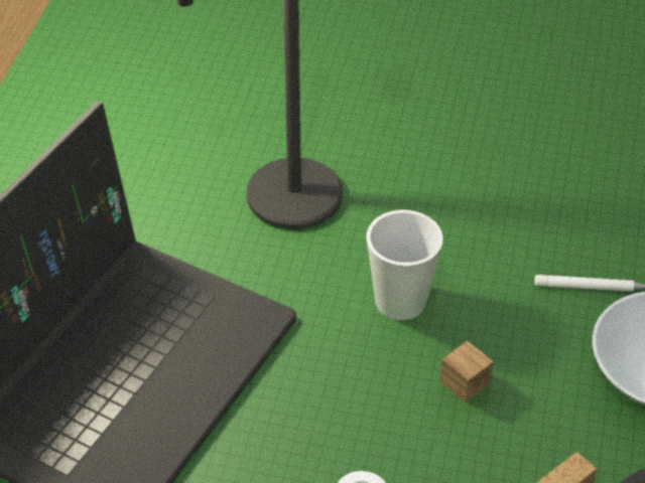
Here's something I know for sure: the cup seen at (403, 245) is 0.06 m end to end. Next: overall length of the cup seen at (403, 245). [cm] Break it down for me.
True size ≈ 6.0 cm (from the question)
Answer: 6.0 cm
